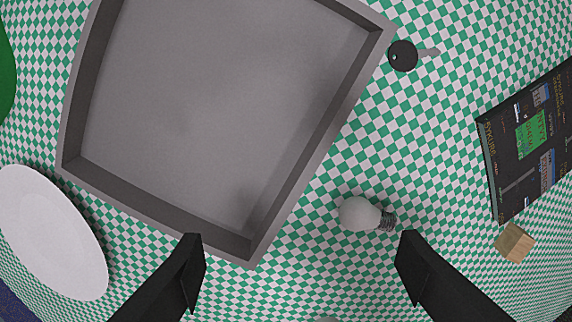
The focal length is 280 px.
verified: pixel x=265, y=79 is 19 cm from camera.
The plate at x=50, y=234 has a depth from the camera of 24 cm.
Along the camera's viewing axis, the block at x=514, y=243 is 23 cm out.
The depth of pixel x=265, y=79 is 19 cm.
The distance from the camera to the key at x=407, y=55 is 18 cm.
